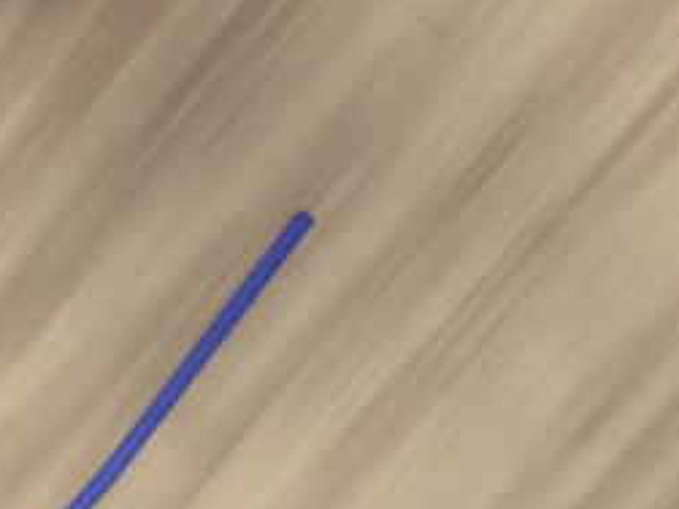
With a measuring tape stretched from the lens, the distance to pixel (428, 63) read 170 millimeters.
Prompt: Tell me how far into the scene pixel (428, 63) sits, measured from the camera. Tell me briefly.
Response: That's 170 millimeters.

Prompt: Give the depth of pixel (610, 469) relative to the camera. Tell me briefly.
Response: That's 180 millimeters.

